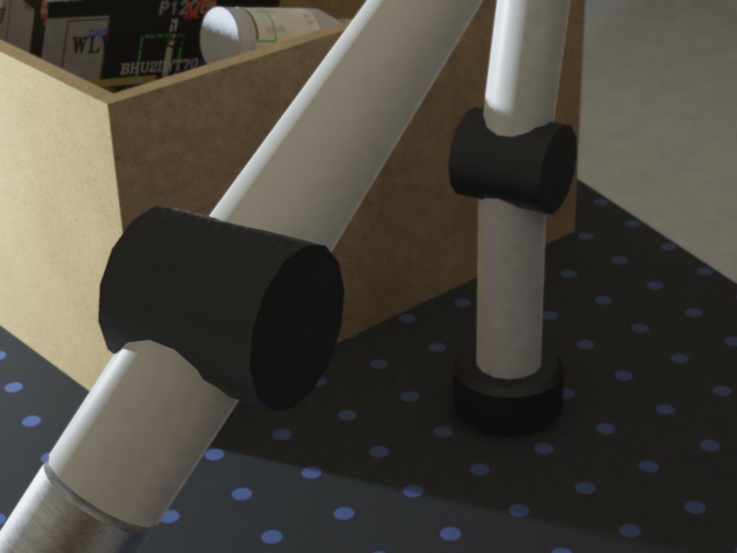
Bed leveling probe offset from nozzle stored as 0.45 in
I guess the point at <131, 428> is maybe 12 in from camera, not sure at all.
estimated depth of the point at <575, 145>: 33.6 in
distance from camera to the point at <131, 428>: 17.6 in
